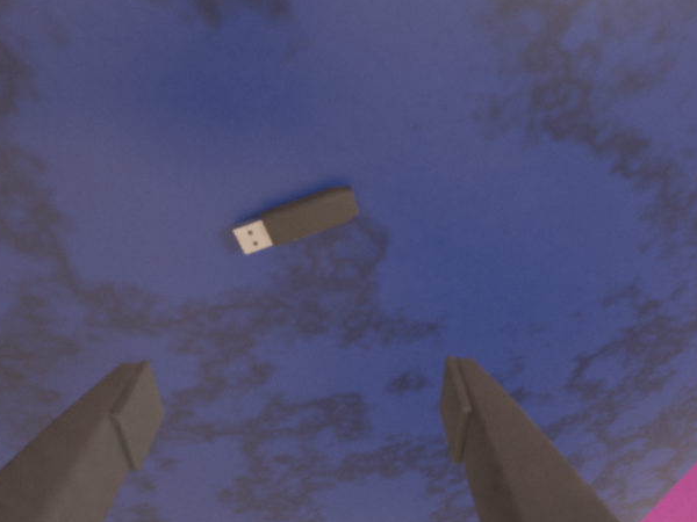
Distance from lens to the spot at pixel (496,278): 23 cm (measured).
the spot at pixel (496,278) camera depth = 23 cm
